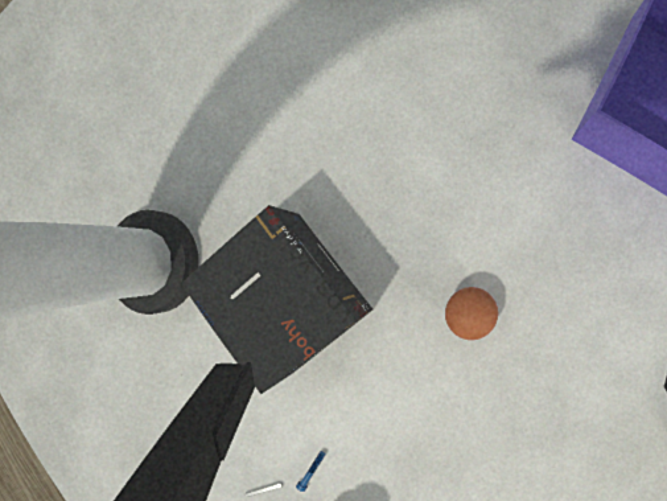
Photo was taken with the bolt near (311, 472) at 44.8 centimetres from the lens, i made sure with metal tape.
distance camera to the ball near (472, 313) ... 38.6 centimetres.
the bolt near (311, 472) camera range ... 44.8 centimetres.
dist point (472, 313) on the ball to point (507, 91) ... 18.8 centimetres.
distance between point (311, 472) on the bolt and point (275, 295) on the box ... 17.4 centimetres.
